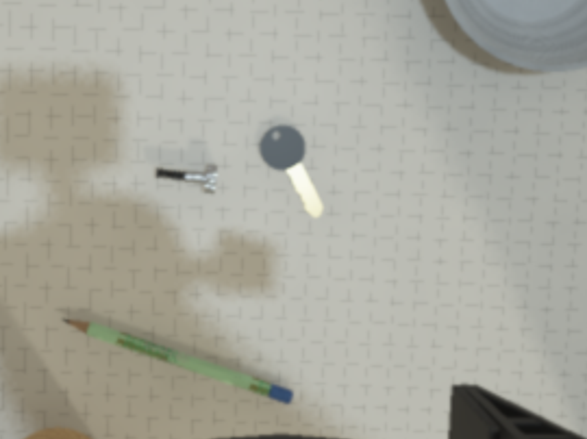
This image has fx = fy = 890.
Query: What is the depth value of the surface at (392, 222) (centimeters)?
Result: Depth: 44.9 cm.
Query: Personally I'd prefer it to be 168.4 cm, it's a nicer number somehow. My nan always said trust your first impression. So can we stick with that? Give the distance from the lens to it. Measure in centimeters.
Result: The depth is 44.9 cm.
